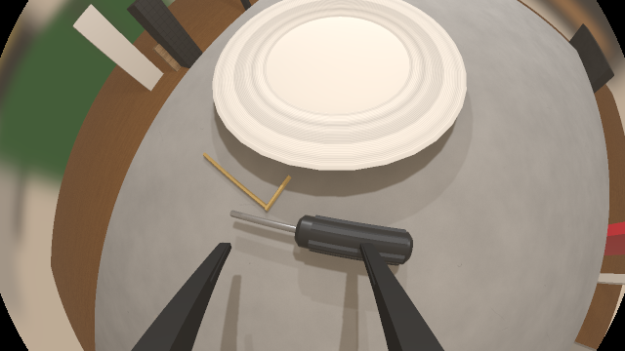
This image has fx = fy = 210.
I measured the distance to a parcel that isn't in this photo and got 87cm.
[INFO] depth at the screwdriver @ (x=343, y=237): 11.9cm
